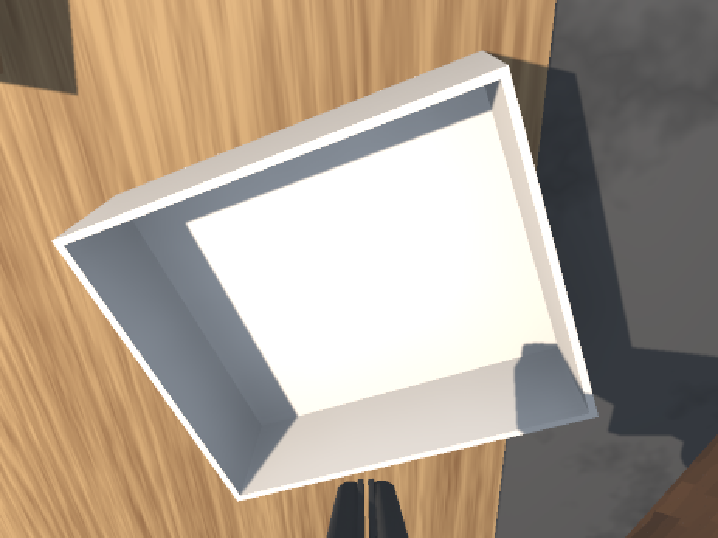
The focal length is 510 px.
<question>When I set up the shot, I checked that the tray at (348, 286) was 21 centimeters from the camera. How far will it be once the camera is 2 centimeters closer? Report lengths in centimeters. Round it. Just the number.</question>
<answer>19</answer>
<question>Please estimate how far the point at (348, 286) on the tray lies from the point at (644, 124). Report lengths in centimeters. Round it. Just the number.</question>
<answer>12</answer>
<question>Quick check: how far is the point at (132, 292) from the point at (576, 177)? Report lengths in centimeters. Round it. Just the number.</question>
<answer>17</answer>
